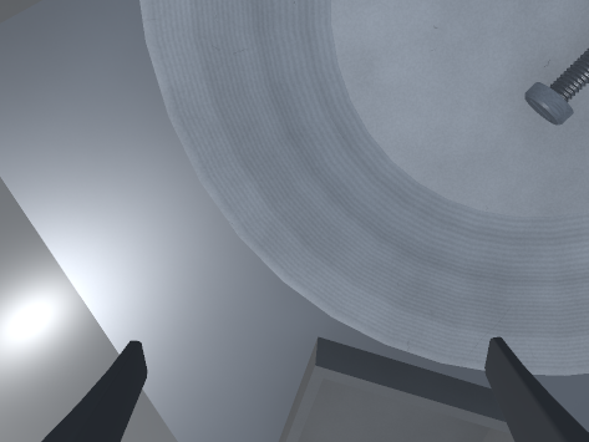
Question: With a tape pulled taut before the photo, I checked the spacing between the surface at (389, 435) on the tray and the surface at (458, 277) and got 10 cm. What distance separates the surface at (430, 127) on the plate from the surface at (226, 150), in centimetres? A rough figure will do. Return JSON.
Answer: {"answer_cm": 8}

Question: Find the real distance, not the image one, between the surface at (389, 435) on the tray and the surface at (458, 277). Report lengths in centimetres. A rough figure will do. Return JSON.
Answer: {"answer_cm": 10}

